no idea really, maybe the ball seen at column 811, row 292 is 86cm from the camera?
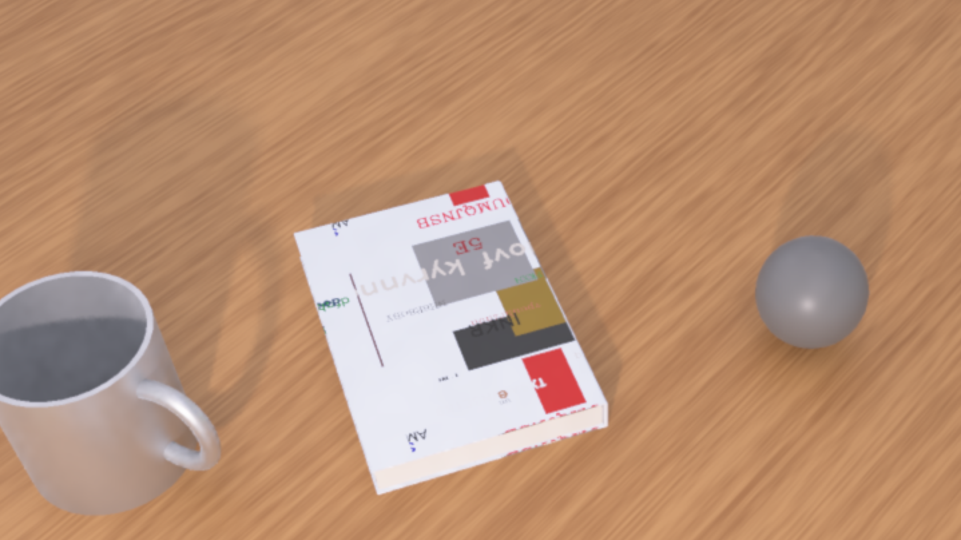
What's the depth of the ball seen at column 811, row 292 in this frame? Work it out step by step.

Actual size ~ 6.0 cm
Edge pixels: (771, 332), (852, 251)
Size in the image = sqrt((852 - 771)**2 + (332 - 251)**2) = 115 px
Focal length ~ 1360 px
Distance from the camera = focal length * actual size / size in the image = 1360 * 6.0 / 115 = 71.0 cm
